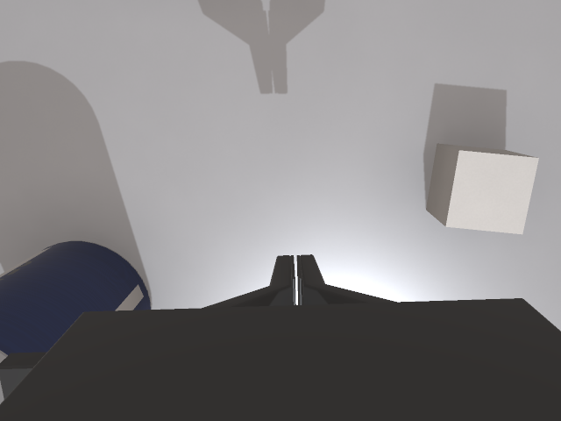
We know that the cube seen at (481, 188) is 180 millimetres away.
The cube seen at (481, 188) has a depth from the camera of 180 millimetres.
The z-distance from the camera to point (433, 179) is 206 millimetres.
